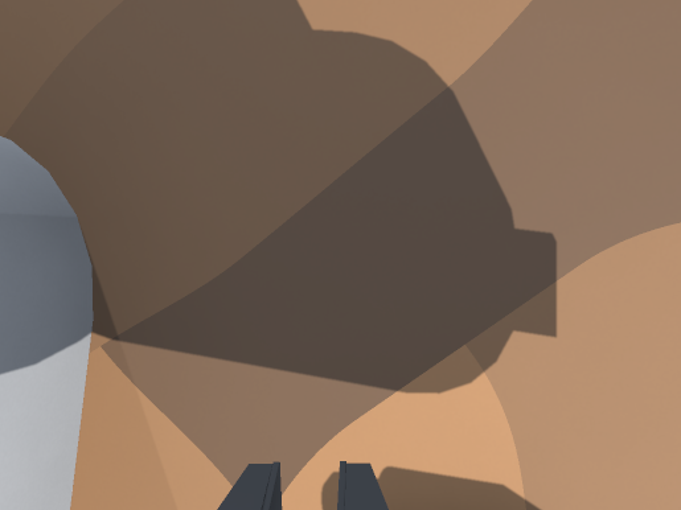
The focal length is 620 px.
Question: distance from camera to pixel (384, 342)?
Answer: 12.6 centimeters

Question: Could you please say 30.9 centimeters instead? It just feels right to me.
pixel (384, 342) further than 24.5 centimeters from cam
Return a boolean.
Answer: false

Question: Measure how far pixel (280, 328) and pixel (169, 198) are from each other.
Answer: 3.7 centimeters

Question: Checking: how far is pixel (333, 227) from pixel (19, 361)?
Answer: 6.7 centimeters

